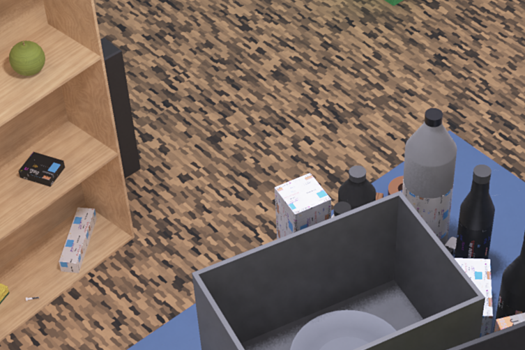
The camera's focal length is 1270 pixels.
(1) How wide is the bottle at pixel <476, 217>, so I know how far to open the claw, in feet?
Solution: 0.2 feet
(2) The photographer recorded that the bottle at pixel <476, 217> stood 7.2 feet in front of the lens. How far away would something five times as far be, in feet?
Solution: 36 feet
